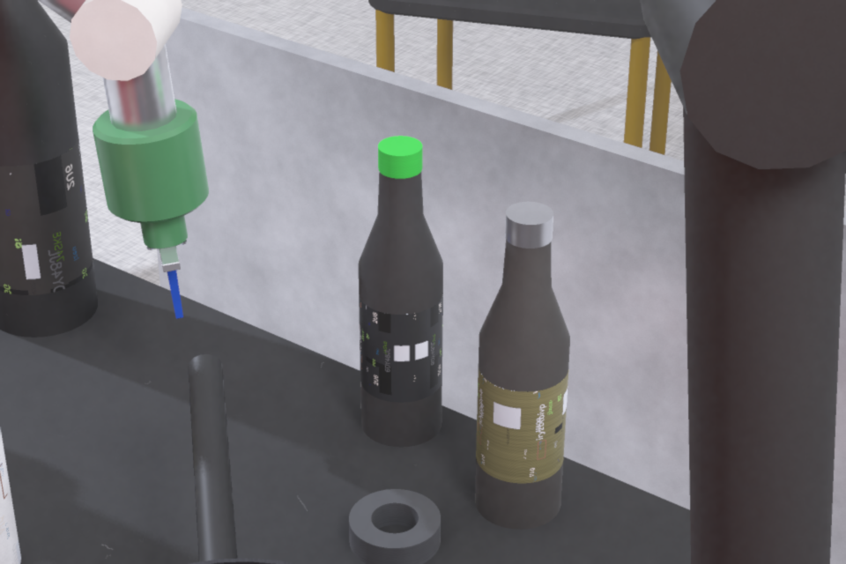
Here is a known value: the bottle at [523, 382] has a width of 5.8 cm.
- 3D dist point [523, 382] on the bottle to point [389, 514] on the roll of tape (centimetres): 14.3
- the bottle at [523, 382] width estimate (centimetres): 5.8
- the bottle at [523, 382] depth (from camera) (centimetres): 108.5
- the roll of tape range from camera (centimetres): 114.8
